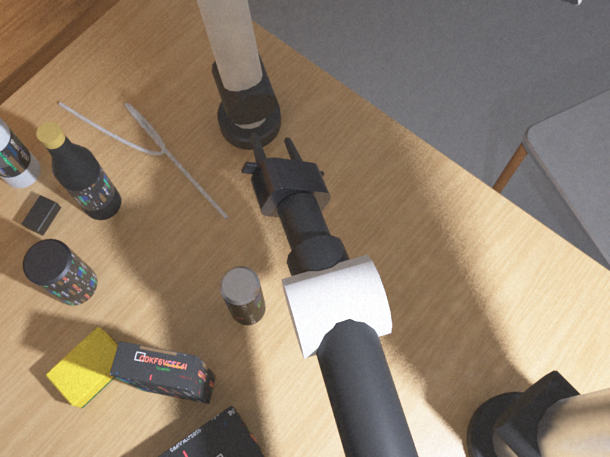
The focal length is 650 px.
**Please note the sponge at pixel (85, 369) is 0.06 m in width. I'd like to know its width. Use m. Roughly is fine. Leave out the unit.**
0.06

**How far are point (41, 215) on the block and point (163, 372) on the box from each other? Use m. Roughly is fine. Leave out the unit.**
0.34

